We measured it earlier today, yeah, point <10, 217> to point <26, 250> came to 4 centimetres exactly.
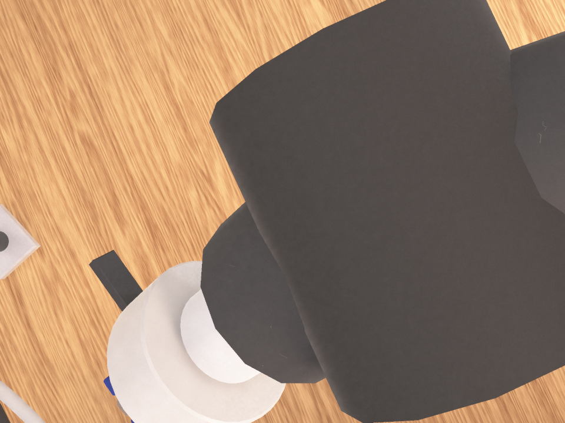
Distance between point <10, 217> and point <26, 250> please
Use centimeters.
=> 4 centimetres.
